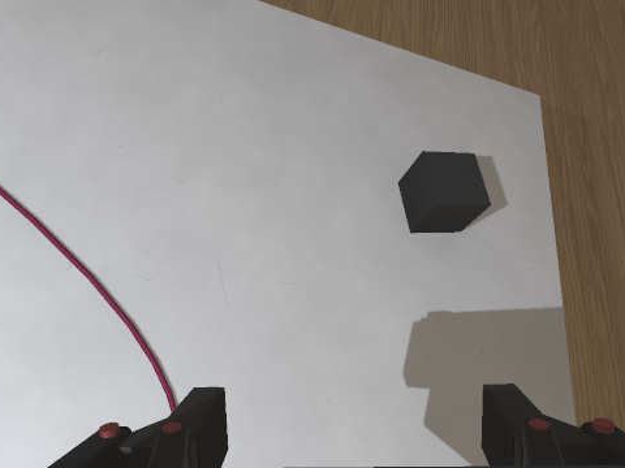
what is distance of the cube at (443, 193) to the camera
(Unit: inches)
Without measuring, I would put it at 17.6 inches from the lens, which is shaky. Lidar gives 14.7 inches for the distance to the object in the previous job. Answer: Somewhere near 15.9 inches.
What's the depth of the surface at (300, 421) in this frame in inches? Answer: The camera is 13.8 inches from the surface at (300, 421).
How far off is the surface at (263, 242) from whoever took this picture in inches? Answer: The surface at (263, 242) sits about 15.7 inches away.
